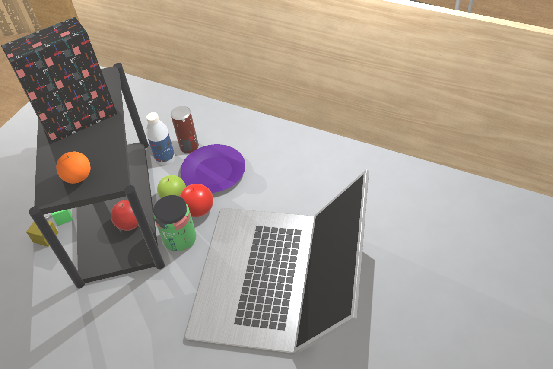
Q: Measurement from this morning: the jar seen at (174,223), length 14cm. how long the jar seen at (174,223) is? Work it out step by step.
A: True size ≈ 14.0 cm (from the question)
Answer: 14.0 cm
